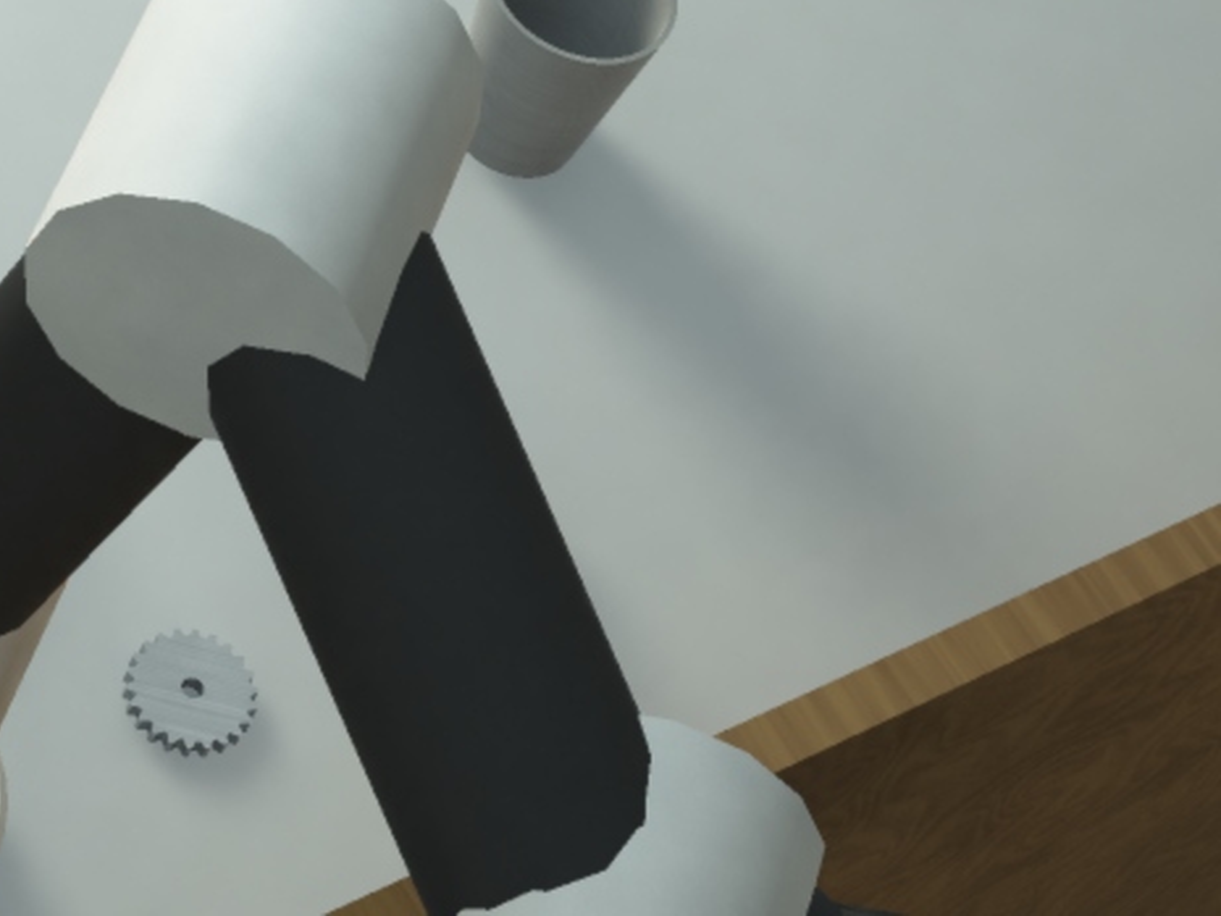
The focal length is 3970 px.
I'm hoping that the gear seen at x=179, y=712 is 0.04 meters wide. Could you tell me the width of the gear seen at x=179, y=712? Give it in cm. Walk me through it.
Distance ≈ 162.5 cm
Opposite edges: (130, 669), (252, 718)
Size in pixels = √((252 − 130)² + (718 − 669)²) = 131 px
True size = distance × size in pixels ÷ focal length = 162.5 × 131 ÷ 3970 = 5.4 cm
